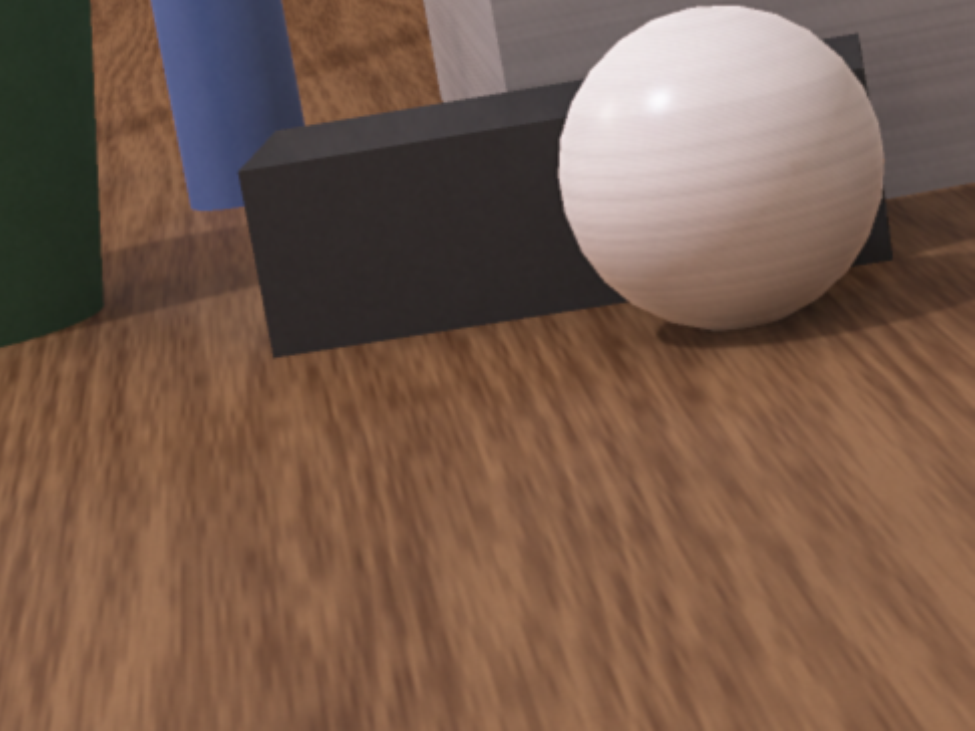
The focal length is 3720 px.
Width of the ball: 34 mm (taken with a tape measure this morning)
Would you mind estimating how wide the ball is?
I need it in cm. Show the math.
Physical size = 3.4 cm, as given
No estimate is needed, so the answer is 3.4 cm.
